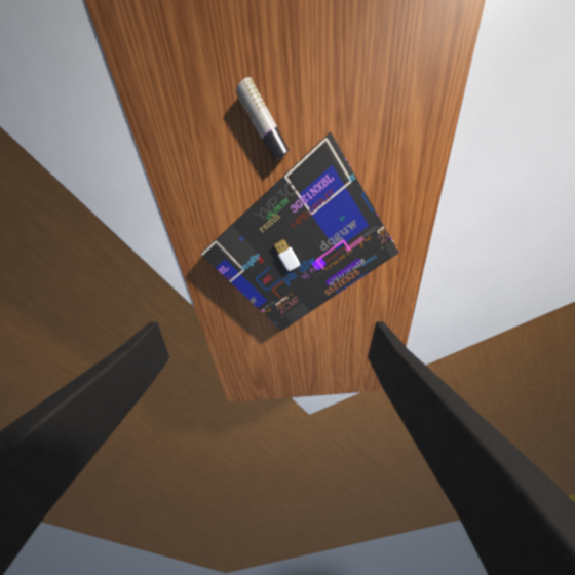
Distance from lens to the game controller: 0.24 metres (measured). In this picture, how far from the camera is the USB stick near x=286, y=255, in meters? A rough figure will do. 0.22 metres.
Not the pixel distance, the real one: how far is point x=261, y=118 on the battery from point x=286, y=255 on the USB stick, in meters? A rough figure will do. 0.13 metres.
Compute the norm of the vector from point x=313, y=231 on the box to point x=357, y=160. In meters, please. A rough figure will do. 0.09 metres.
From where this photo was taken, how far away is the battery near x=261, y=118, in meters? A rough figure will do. 0.19 metres.
